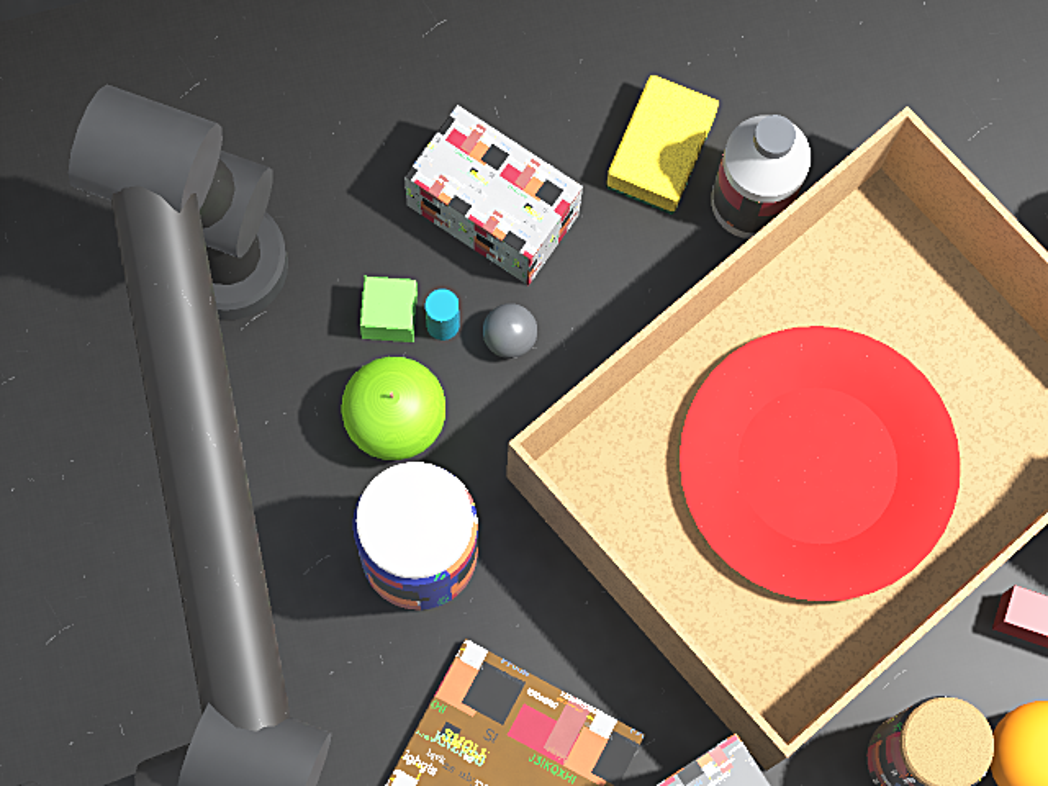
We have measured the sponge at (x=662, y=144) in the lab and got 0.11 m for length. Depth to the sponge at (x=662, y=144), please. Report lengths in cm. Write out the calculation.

Actual size: about 11.0 cm (given)
Edge pixels: (638, 200), (685, 88)
Size in the image = sqrt((685 - 638)^2 + (200 - 88)^2) = 121 px
Focal length: about 2280 px
Depth = focal length * actual size / size in the image = 2280 * 11.0 / 121 = 207.3 cm
